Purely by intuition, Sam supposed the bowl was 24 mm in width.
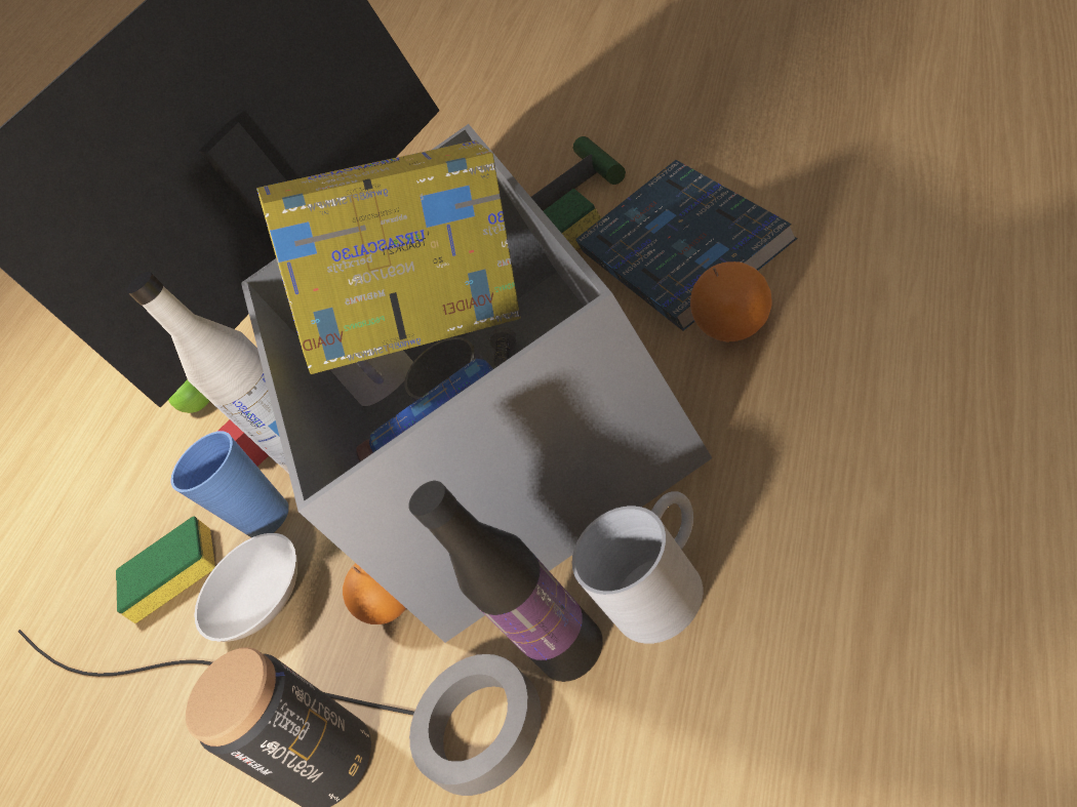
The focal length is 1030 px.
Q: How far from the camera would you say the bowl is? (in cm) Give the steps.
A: True span ≈ 12.9 cm
Edges: (202, 634), (292, 545)
Span in pixels = √((292 − 202)² + (634 − 545)²) = 127 px
Depth = focal length × true span / span in pixels = 1030 × 12.9 / 127 = 104.6 cm
